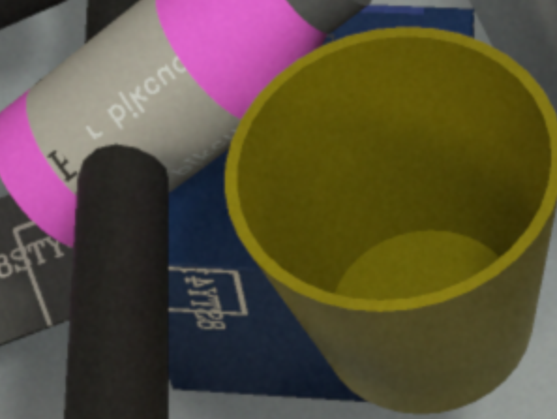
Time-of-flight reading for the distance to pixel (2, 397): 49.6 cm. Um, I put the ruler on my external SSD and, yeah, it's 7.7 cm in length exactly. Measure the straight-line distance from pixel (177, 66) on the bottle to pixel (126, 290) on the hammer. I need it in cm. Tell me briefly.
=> I get 5 cm.
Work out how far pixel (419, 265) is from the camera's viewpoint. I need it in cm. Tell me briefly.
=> The depth is 42.5 cm.
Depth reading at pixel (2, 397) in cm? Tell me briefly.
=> 49.6 cm.
